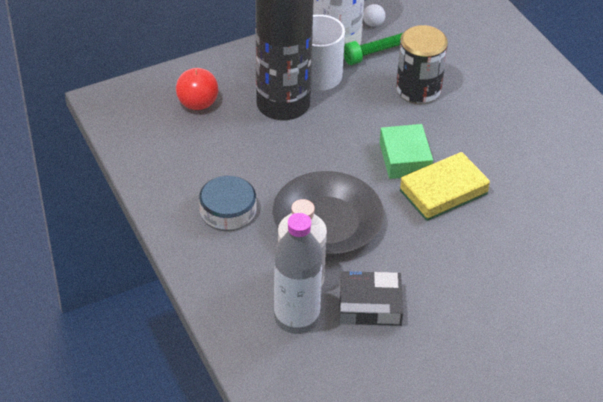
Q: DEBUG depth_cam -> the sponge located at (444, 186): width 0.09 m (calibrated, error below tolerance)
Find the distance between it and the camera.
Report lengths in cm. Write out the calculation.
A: Actual span ≈ 9.0 cm, as given
Edges: (434, 163), (455, 208)
Apparent span = sqrt((455 - 434)^2 + (208 - 163)^2) = 50 px
Focal length ≈ 1280 px
Distance from the camera = focal length * actual span / apparent span = 1280 * 9.0 / 50 = 230.4 cm
